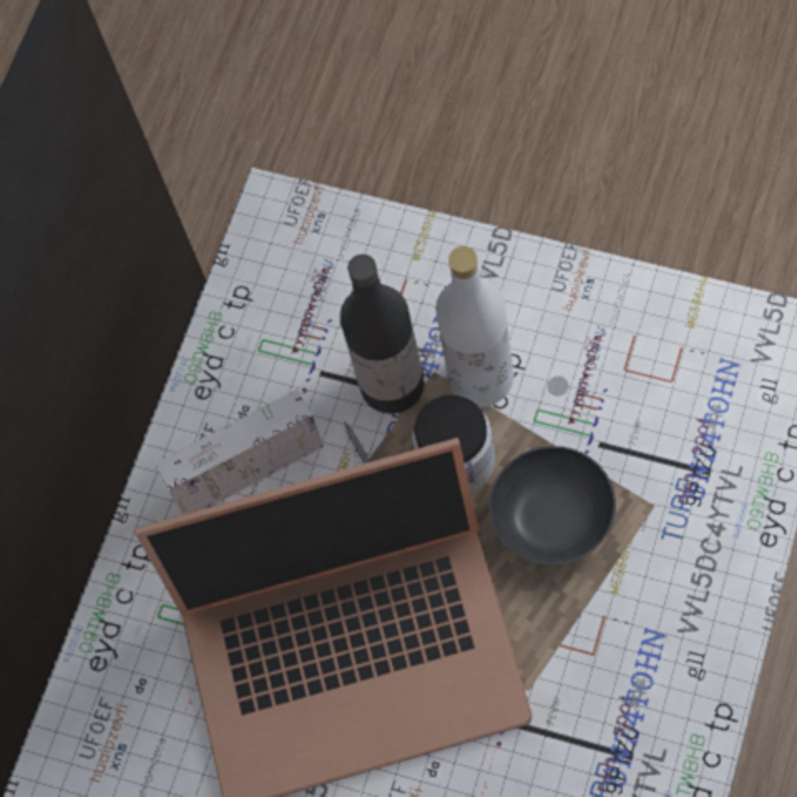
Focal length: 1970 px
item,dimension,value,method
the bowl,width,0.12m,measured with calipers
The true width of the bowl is 0.12m.
